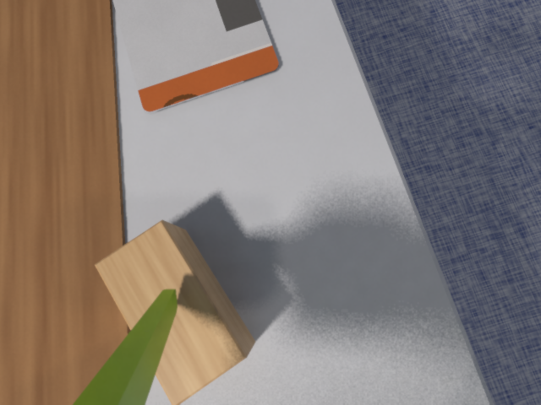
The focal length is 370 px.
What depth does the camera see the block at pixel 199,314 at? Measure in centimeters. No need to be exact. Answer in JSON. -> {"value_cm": 10}
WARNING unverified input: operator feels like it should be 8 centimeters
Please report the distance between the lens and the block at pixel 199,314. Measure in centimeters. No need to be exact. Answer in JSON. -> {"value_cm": 10}
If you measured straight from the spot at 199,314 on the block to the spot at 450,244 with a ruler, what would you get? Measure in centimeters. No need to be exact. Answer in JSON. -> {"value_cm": 79}
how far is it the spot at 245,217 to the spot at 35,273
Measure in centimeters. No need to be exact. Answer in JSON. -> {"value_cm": 8}
